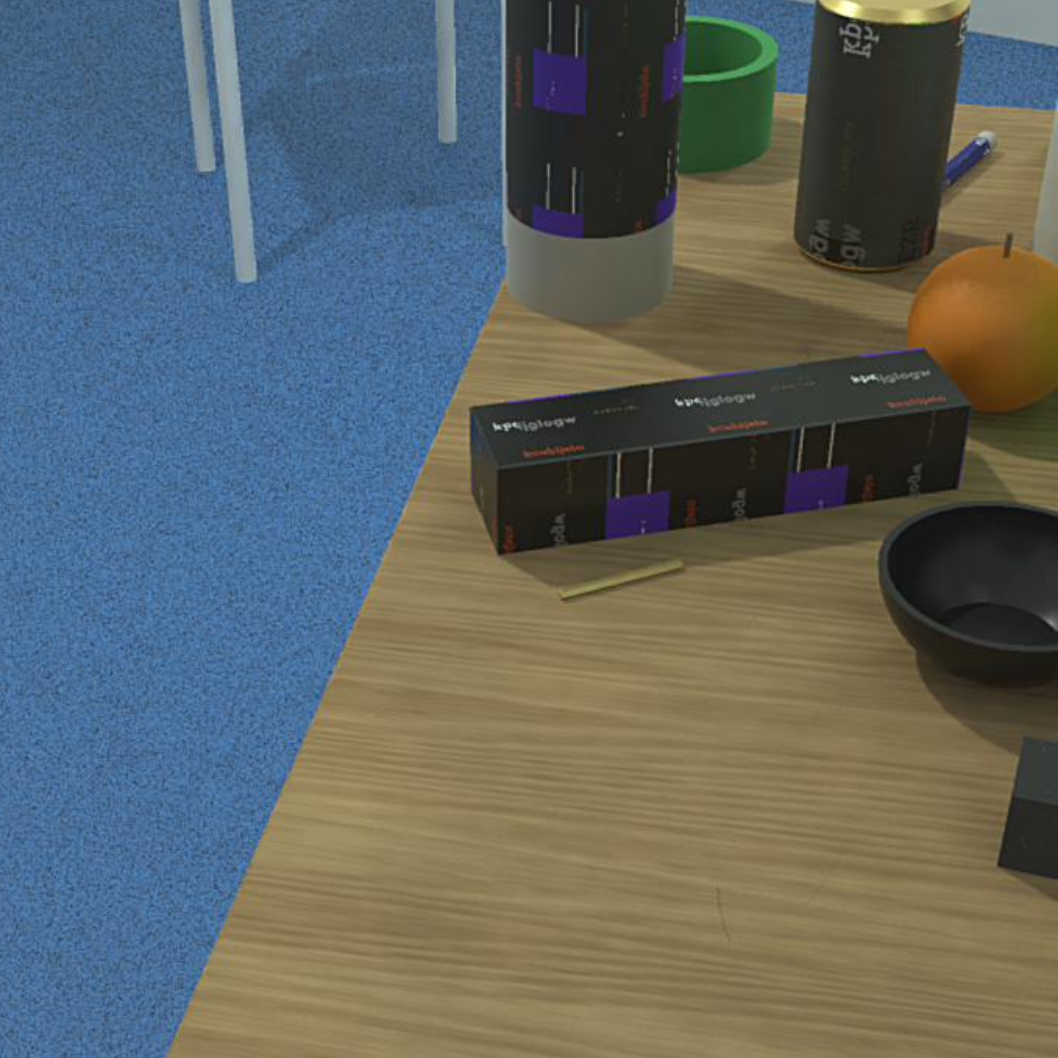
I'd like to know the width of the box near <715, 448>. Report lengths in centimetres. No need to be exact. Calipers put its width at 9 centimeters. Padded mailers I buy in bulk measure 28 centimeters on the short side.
9 centimeters
